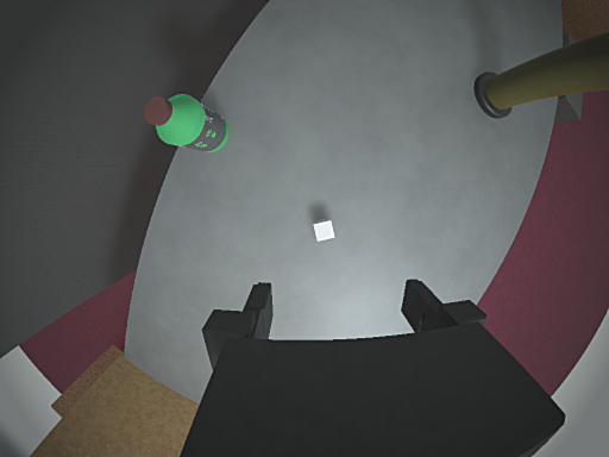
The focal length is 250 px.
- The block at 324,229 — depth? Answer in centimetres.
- 35.3 centimetres
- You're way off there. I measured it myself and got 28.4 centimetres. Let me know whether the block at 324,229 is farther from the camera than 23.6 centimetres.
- yes
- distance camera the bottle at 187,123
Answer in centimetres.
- 18.9 centimetres
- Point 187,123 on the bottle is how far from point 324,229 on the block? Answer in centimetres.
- 18.5 centimetres
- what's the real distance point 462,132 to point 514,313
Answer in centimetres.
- 152.7 centimetres
